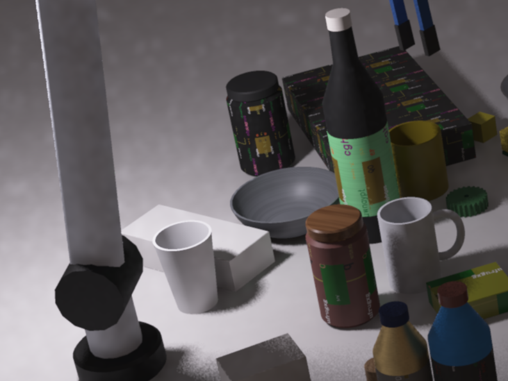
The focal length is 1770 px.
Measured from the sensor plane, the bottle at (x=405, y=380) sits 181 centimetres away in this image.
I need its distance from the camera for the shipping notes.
181 centimetres.
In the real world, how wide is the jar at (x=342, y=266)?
About 7 centimetres.
